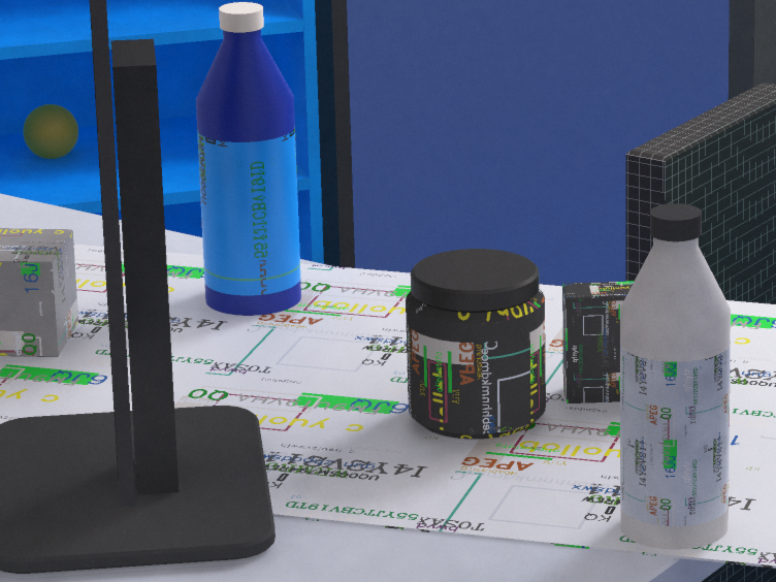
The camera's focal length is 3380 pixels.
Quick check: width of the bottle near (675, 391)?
approximately 0.06 metres

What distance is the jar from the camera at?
approximately 2.13 metres

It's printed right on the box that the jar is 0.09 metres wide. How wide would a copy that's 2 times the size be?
0.18 metres

